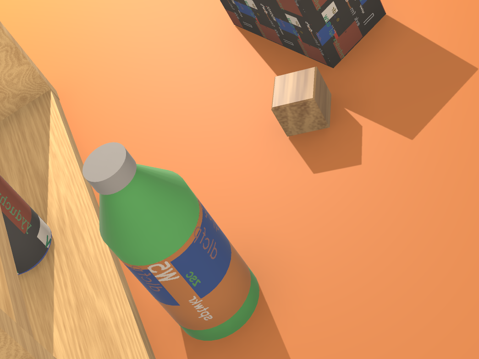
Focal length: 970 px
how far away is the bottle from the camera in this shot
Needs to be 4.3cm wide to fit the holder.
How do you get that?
Actual size ~ 6.2 cm
Edge pixels: (130, 271), (203, 207)
Size in pixels = sqrt((203 - 130)**2 + (271 - 207)**2) = 97 px
Distance from the camera = focal length * actual size / size in pixels = 970 * 6.2 / 97 = 62.0 cm
